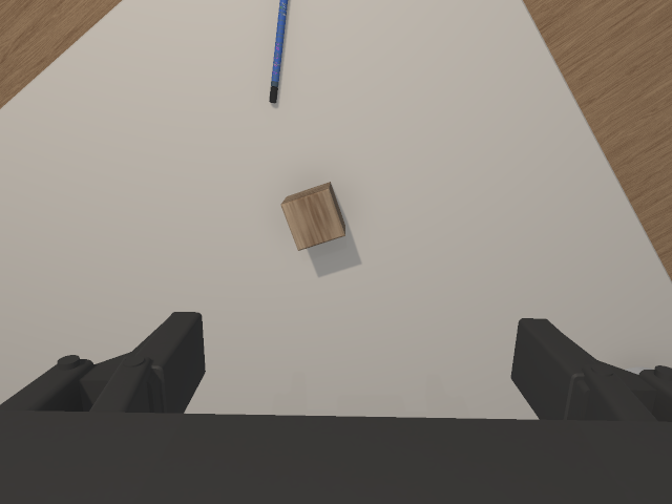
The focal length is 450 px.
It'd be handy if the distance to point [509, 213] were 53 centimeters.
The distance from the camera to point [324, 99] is 42 centimeters.
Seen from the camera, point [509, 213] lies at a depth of 44.8 centimeters.
